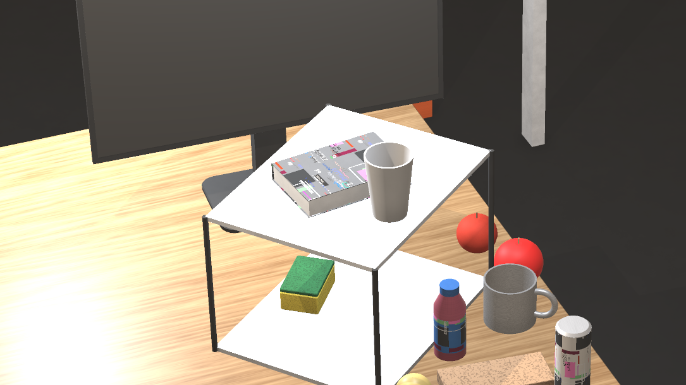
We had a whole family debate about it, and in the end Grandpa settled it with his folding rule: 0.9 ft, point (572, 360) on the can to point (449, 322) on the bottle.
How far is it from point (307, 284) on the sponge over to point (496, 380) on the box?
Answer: 1.5 ft.
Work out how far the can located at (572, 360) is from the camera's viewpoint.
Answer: 15.8 ft.
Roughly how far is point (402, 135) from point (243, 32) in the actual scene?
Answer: 1.4 ft.
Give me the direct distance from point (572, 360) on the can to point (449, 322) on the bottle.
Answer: 0.9 ft.
